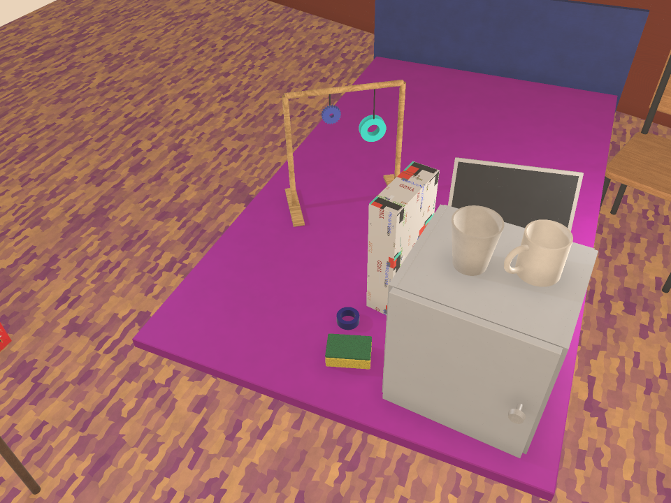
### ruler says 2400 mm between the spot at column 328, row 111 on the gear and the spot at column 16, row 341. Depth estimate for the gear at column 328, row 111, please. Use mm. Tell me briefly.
Depth: 1904 mm.

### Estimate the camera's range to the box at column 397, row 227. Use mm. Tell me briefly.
Depth: 1526 mm.

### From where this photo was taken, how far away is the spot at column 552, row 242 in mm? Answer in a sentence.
The camera is 1298 mm from the spot at column 552, row 242.

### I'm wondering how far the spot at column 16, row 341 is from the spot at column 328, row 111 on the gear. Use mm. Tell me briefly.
2400 mm

